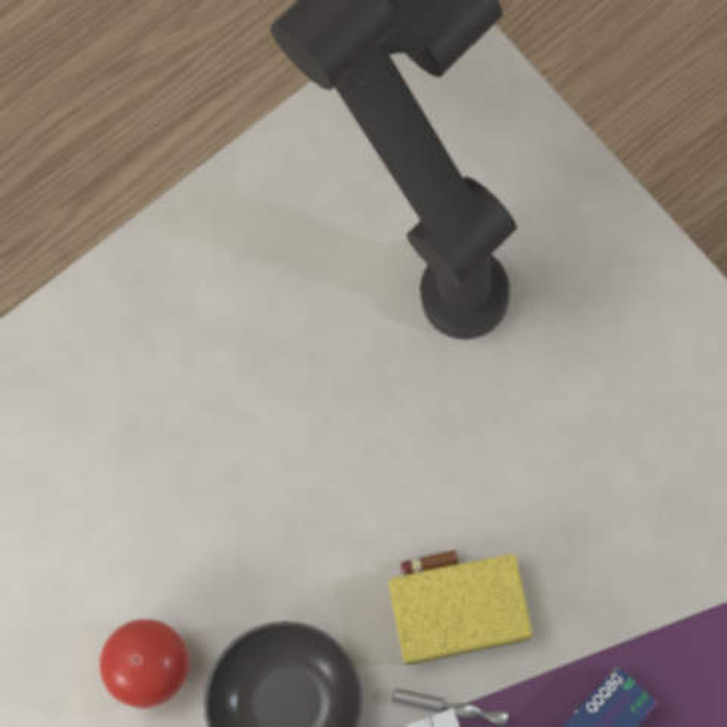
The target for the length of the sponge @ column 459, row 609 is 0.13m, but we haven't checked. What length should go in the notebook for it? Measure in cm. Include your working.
Depth ≈ 153.2 cm
Edges: (395, 622), (523, 596)
Apparent size = √((523 - 395)² + (622 - 596)²) = 131 px
Focal length ≈ 1800 px
Physical size = depth · apparent size / focal length = 153.2 · 131 / 1800 = 11.1 cm
